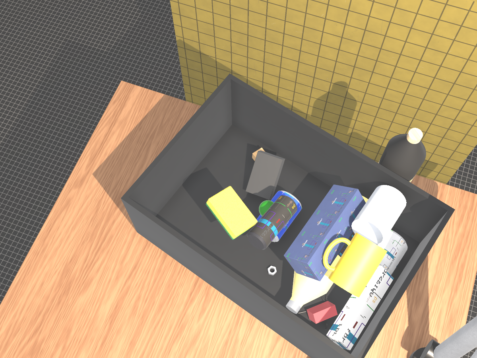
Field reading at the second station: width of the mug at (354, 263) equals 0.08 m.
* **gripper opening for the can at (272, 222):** 0.04 m.
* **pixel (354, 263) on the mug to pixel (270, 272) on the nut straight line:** 0.2 m.
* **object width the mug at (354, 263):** 0.08 m.
